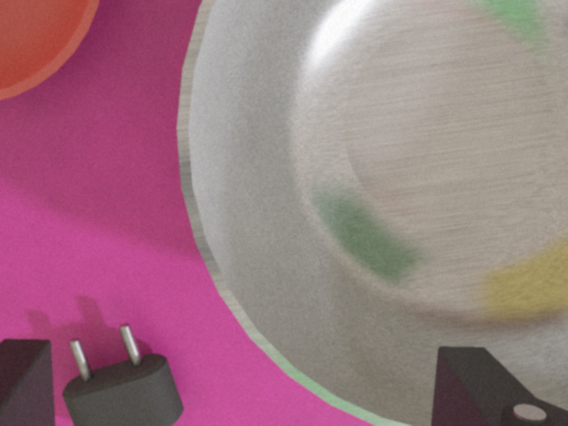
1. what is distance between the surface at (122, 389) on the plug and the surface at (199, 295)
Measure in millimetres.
43 mm.
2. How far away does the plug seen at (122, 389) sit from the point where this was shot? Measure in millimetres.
229 mm.
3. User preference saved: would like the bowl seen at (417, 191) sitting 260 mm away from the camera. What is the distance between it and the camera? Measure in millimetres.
238 mm.
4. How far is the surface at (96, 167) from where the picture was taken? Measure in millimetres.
232 mm.
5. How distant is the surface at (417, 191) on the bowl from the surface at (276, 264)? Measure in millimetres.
62 mm.
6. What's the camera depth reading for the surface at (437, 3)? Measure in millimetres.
225 mm.
